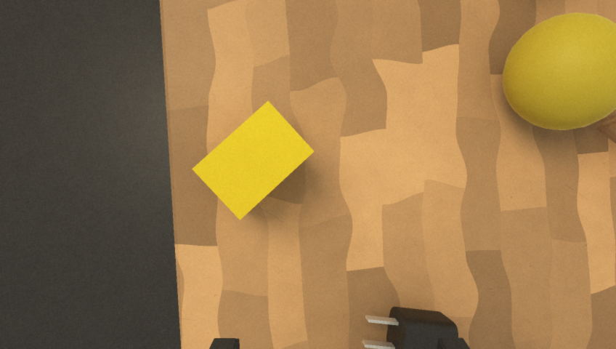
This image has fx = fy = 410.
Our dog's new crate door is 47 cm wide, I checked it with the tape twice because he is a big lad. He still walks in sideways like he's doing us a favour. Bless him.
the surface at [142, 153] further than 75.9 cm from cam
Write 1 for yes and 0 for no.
1
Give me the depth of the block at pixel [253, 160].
17.4 cm
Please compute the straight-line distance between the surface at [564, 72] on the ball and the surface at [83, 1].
124.3 cm
